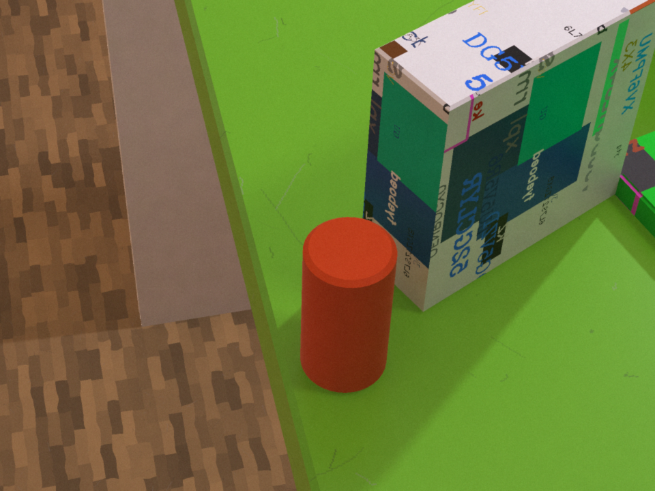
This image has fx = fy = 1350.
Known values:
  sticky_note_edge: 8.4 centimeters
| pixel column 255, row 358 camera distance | 125 centimeters |
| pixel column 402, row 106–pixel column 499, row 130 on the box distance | 3 centimeters |
